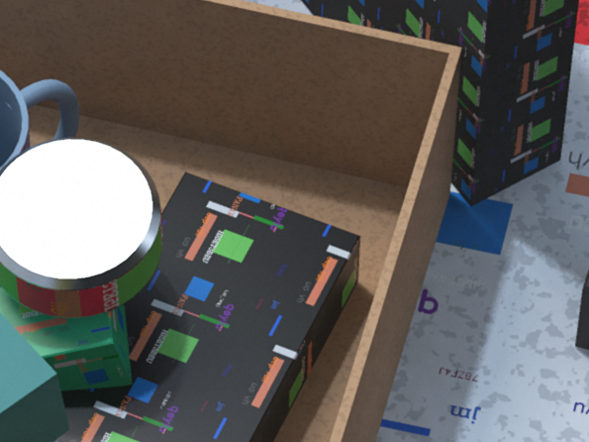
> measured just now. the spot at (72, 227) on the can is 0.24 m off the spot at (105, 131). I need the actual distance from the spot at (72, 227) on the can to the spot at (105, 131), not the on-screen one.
Based on your figure, 0.24 m.
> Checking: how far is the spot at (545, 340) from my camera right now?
That's 2.58 m.
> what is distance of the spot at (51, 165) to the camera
That's 2.46 m.
